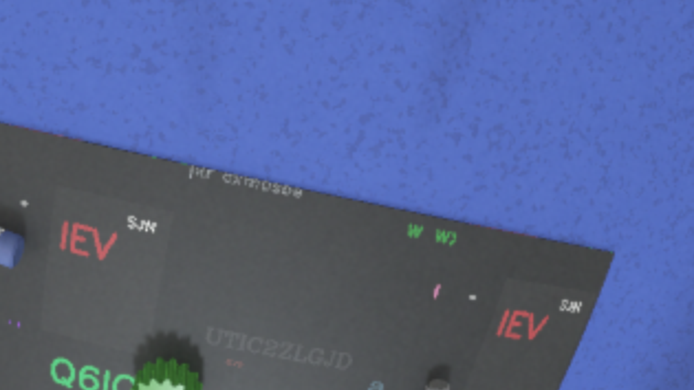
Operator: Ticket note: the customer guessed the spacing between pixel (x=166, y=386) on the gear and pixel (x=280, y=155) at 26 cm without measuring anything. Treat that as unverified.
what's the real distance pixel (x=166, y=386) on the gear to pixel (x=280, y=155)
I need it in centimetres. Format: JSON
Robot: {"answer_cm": 10.6}
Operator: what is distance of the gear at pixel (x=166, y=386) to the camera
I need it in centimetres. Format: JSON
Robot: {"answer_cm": 23.6}
